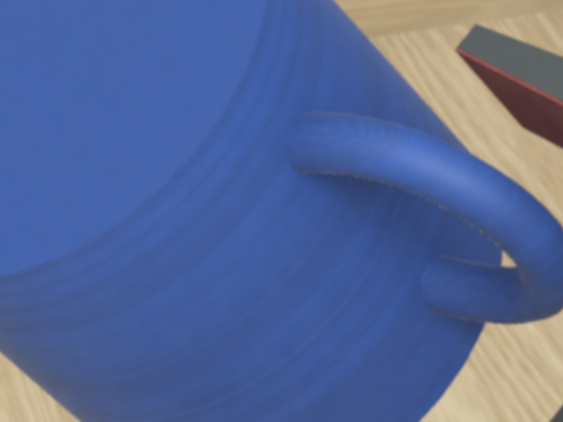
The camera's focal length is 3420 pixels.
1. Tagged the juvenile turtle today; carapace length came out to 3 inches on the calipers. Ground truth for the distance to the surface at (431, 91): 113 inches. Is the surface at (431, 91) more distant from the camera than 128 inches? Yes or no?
No.
